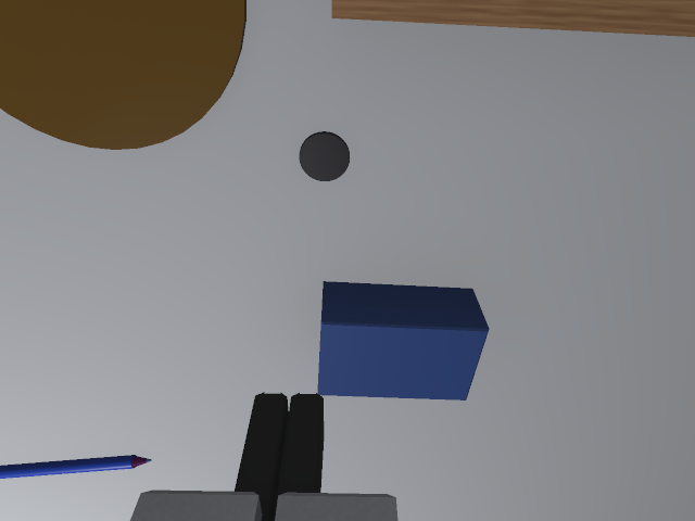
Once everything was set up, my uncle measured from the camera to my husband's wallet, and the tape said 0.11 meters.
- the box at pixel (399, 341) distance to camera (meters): 0.181
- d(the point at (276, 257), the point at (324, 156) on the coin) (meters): 0.05
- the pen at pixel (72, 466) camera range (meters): 0.261
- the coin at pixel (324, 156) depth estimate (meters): 0.165
